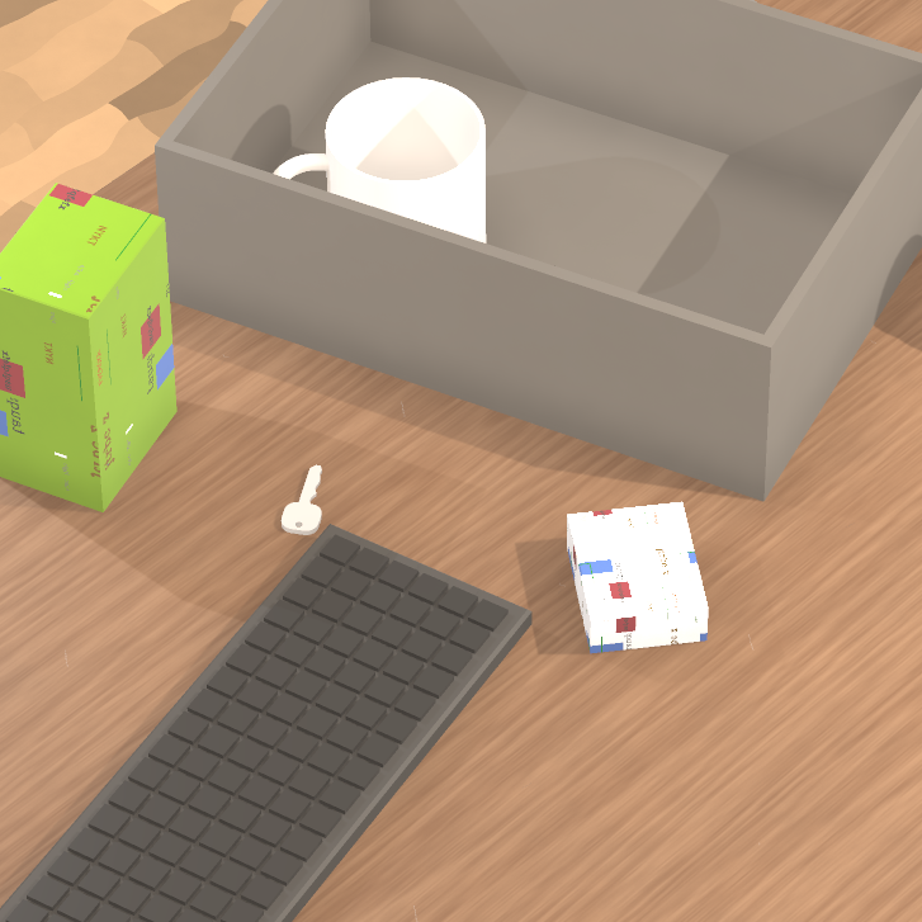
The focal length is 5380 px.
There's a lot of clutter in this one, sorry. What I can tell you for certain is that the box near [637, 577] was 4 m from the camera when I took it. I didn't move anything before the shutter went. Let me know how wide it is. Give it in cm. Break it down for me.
Distance from the camera ≈ 400.0 cm (as stated)
Edge pixels: (575, 584), (698, 570)
Apparent span = √((698 − 575)² + (584 − 570)²) = 124 px
True span = distance from the camera × apparent span / focal length = 400.0 × 124 / 5380 = 9.2 cm
